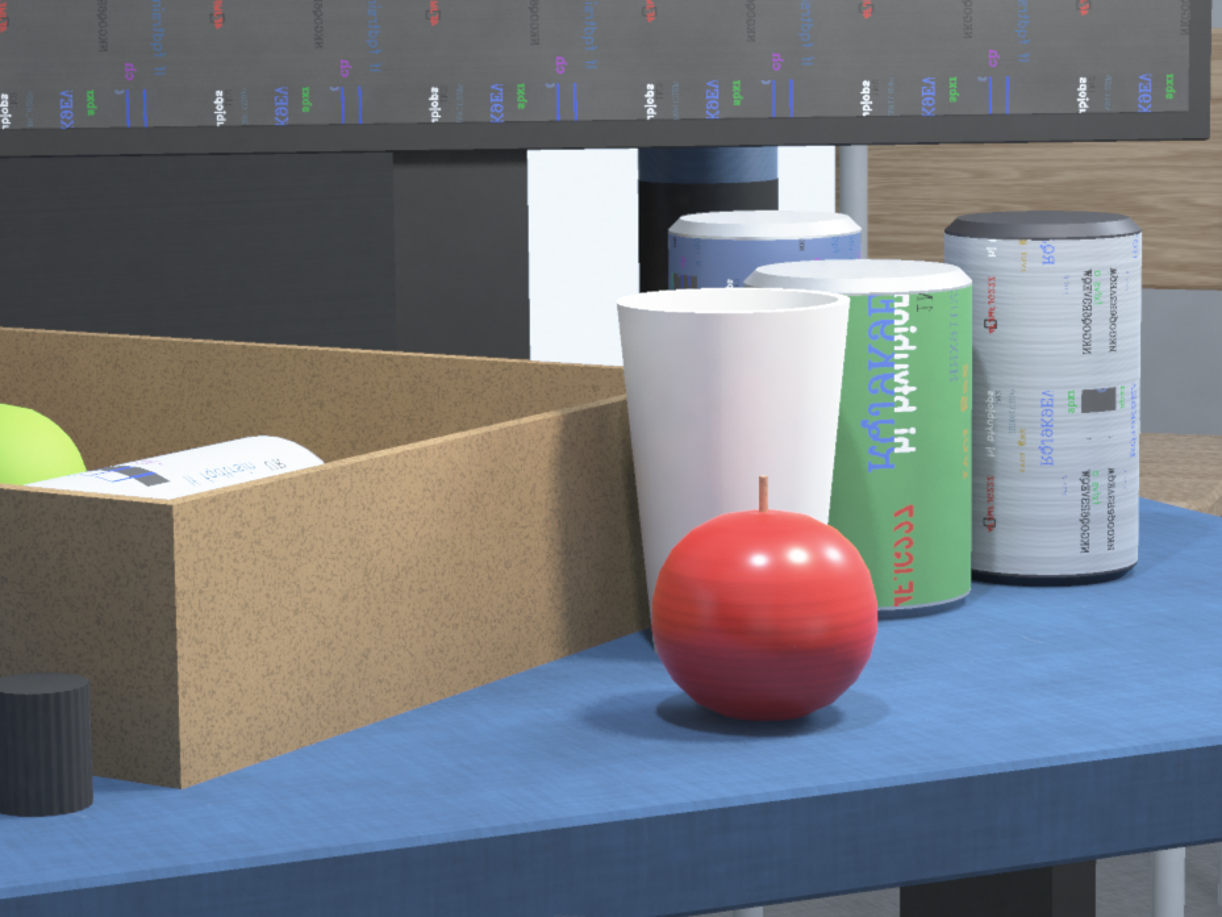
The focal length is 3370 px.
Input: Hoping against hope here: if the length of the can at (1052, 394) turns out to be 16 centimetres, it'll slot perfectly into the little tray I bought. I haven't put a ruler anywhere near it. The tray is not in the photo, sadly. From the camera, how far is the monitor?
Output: 136 centimetres
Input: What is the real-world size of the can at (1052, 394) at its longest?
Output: 13 centimetres
